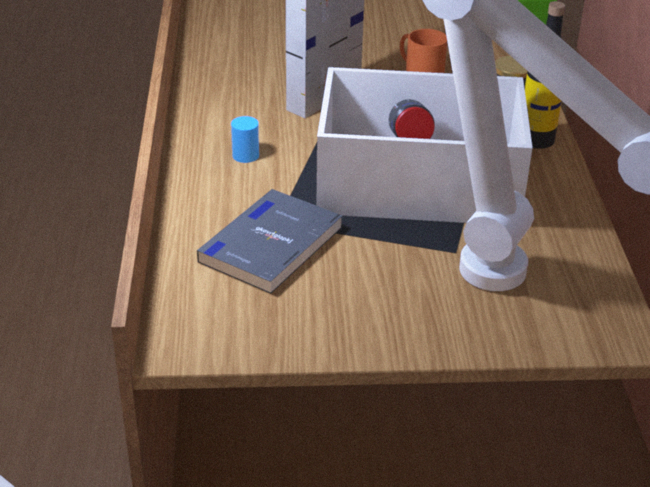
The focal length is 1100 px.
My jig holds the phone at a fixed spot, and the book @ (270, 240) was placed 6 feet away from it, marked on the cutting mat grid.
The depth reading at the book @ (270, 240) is 6 feet.
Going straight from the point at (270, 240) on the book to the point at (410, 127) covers 1 foot.
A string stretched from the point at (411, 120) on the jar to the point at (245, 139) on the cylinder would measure 1 foot.
